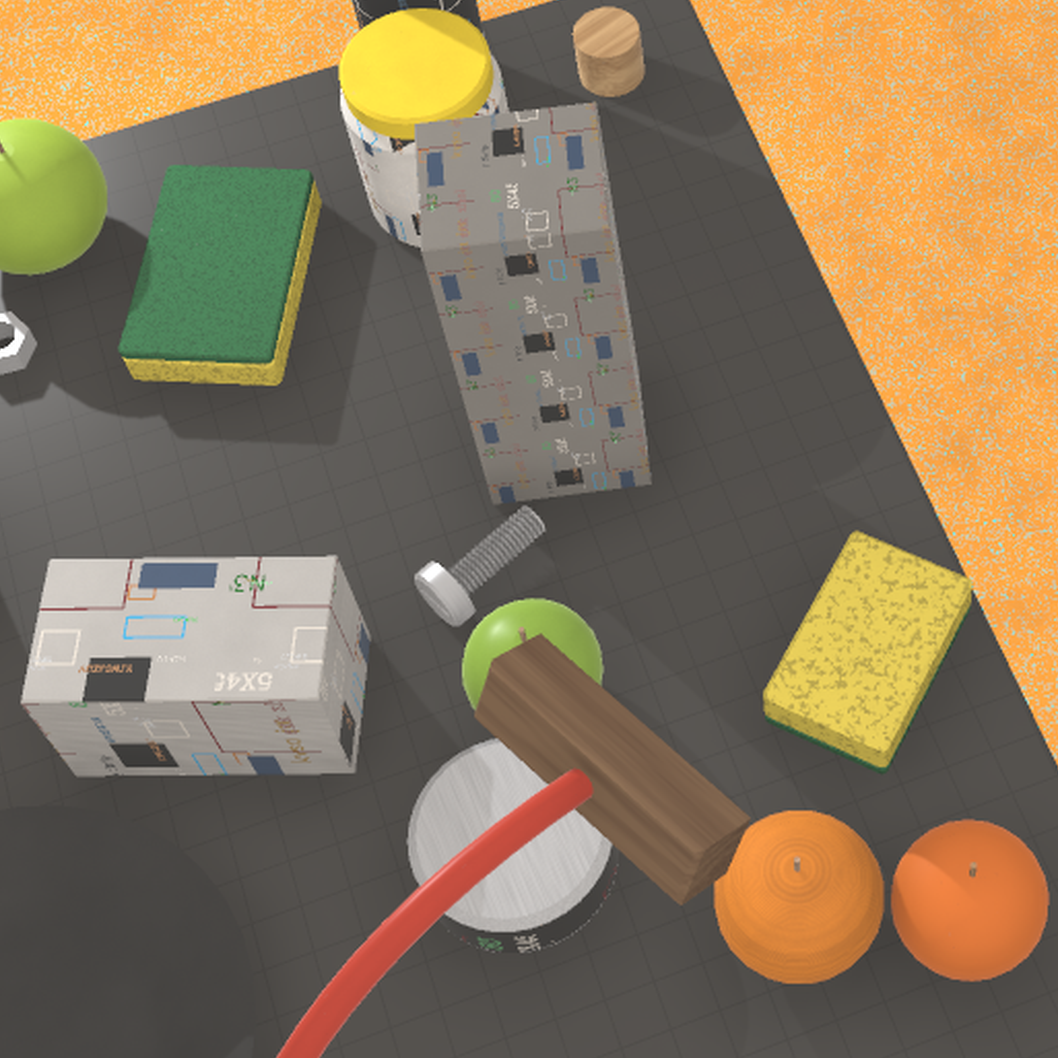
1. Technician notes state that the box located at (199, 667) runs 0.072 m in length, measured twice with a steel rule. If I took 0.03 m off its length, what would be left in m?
0.042 m.
